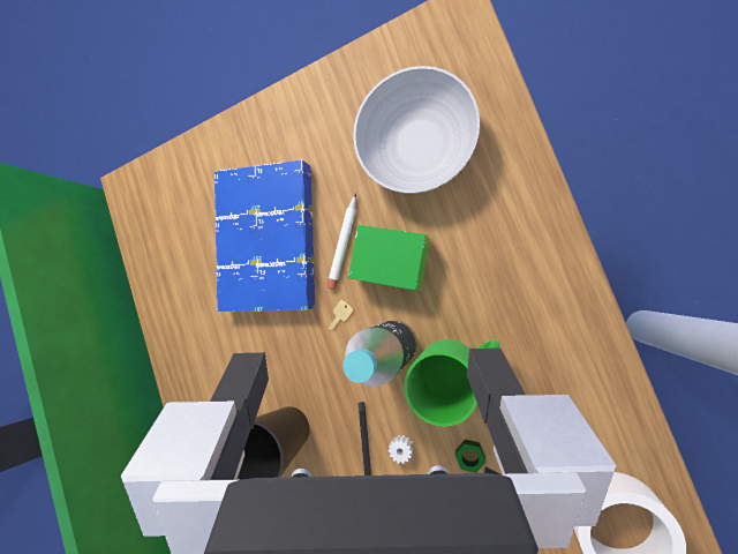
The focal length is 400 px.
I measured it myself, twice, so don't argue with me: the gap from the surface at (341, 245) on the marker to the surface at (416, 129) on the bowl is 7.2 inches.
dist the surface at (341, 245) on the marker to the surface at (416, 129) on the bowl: 7.2 inches
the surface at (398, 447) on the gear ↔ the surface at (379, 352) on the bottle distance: 7.4 inches
